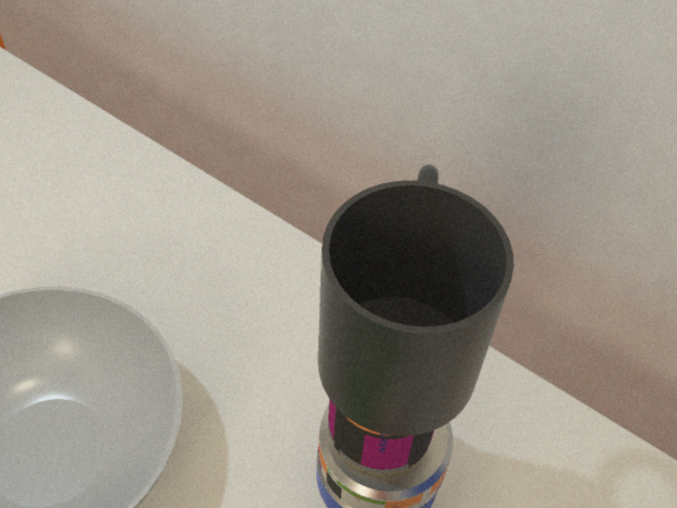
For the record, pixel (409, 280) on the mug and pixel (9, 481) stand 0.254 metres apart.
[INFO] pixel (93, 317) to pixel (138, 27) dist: 0.297 metres
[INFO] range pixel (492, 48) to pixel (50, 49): 0.486 metres
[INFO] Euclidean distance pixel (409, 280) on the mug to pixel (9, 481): 0.254 metres
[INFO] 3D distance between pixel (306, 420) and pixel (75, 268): 0.181 metres
